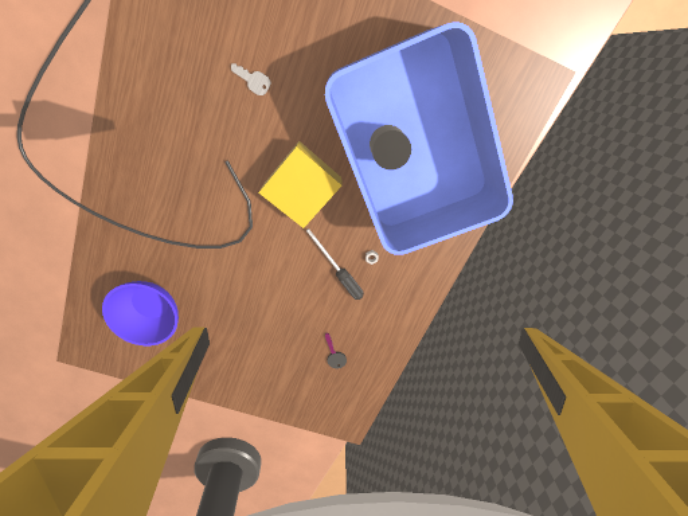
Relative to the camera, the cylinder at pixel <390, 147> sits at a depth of 0.38 meters.
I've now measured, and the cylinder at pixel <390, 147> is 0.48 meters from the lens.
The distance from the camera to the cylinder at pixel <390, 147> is 0.48 meters.
